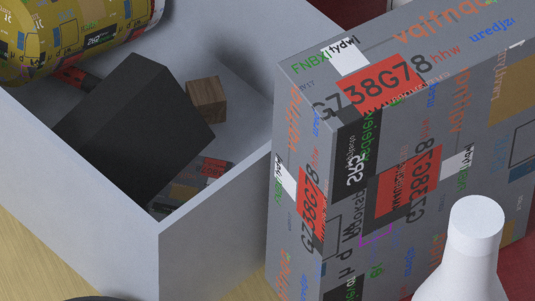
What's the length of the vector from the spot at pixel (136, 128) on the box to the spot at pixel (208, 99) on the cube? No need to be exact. Approx. 12 centimetres
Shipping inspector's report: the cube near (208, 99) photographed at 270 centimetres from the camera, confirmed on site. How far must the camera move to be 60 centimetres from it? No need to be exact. 210 centimetres
